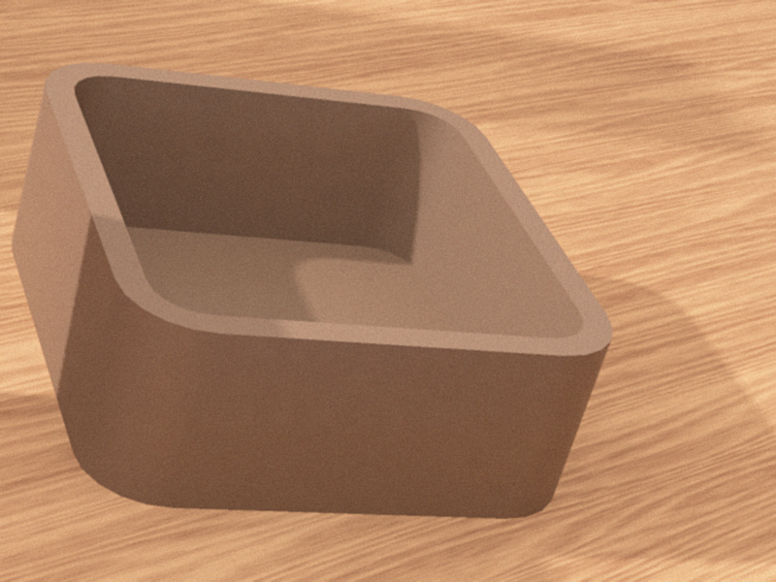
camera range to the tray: 61.1 cm.
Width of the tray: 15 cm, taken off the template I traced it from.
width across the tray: 15 cm.
